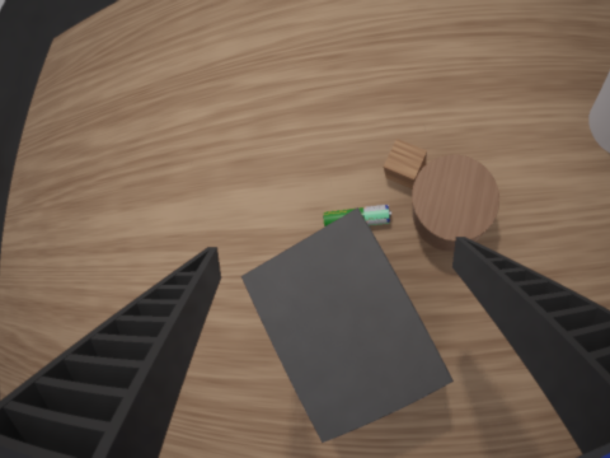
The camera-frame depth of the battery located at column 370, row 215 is 268 millimeters.
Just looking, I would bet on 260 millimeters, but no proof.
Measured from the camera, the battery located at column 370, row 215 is 268 millimeters away.
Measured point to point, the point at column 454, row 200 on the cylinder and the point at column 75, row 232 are 398 millimeters apart.
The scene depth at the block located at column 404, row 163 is 258 millimeters.
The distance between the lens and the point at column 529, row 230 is 244 millimeters.
